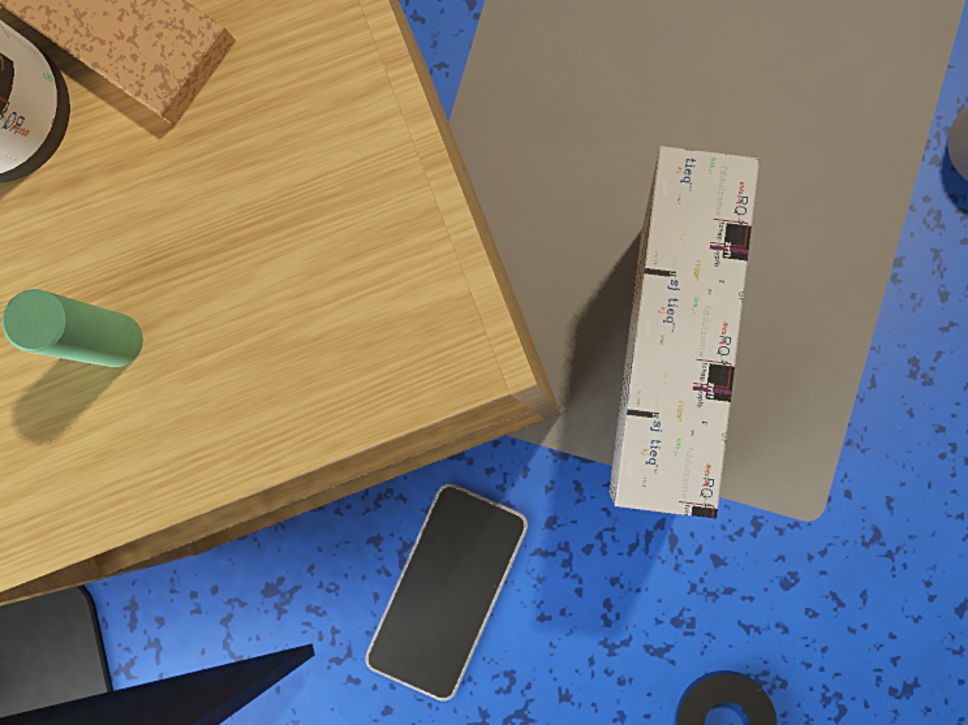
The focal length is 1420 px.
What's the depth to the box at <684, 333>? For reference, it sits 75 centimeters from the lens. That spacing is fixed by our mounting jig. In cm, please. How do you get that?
Distance from the camera ≈ 75.0 cm (as stated)
Answer: 75.0 cm
